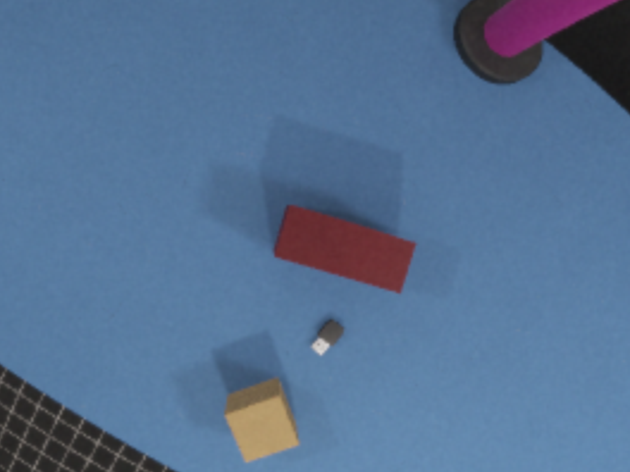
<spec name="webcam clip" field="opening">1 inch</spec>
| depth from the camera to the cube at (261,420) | 16.5 inches. |
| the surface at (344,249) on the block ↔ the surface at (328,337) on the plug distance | 3.9 inches. |
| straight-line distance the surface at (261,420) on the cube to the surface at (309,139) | 9.7 inches. |
